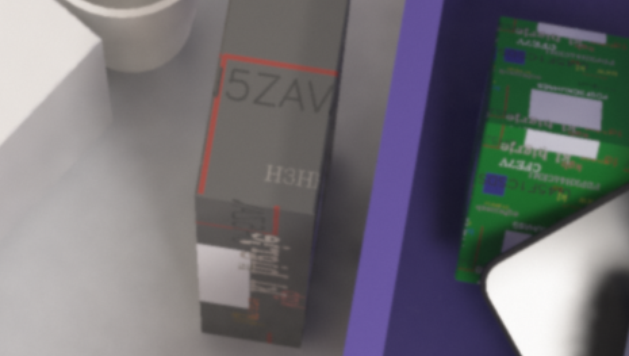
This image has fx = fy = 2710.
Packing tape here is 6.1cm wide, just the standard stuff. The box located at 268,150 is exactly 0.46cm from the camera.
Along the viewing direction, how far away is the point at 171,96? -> 106.4cm
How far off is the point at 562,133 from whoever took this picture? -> 95.6cm
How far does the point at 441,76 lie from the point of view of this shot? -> 106.5cm
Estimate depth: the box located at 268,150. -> Roughly 85.9cm. The 0.46cm figure must have the wrong number or unit.
